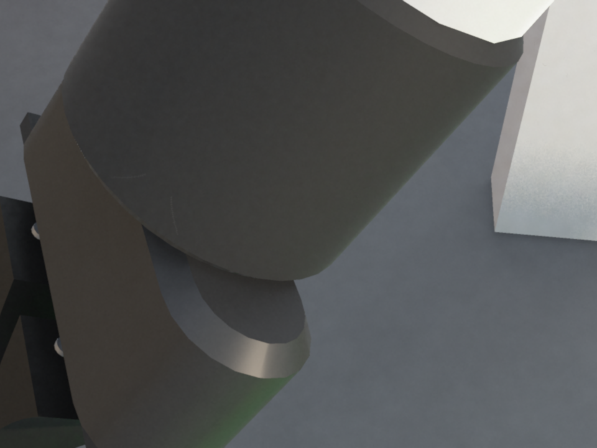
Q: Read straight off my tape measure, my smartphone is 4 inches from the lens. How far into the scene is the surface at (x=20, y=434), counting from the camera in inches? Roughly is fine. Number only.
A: 10
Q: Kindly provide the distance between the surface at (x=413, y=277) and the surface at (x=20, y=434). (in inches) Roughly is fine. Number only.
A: 67
